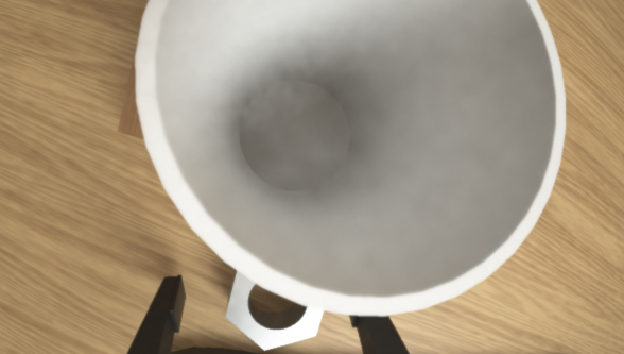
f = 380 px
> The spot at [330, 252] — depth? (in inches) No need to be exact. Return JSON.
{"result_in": 3}
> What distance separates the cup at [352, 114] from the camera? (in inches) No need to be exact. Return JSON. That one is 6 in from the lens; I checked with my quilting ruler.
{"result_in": 6}
